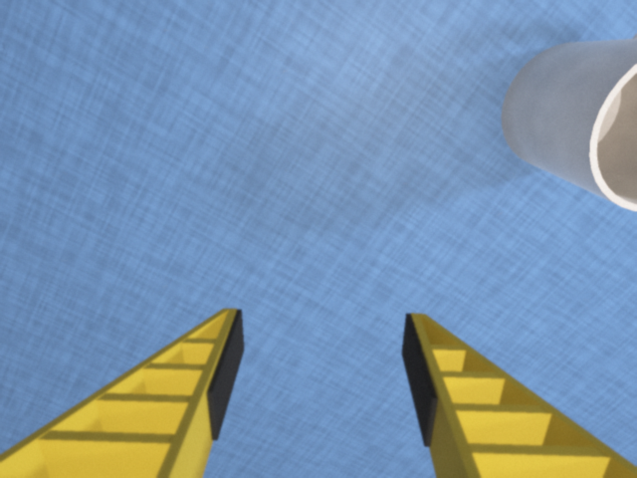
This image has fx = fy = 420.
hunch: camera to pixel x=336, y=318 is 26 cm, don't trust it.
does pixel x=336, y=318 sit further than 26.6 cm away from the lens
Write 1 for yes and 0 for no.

1

